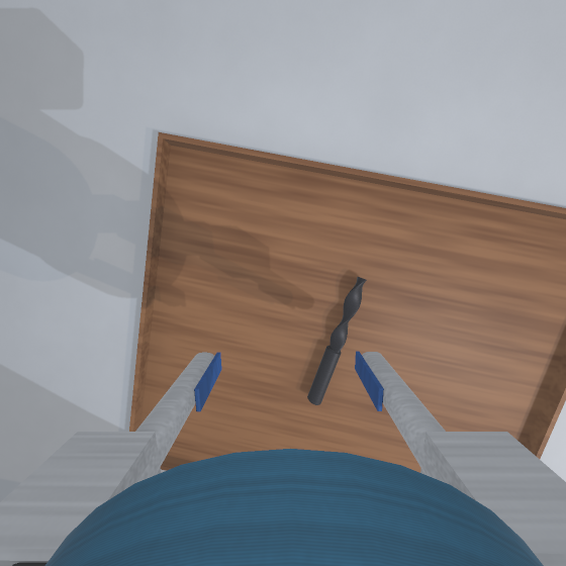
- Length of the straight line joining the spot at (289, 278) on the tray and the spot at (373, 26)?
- about 16.4 cm
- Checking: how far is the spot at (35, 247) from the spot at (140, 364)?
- about 12.1 cm
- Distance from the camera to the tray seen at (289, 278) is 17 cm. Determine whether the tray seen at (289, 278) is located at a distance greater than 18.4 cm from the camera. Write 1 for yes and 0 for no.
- 0
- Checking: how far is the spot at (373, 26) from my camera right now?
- about 14.6 cm
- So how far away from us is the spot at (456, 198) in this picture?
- about 15.4 cm
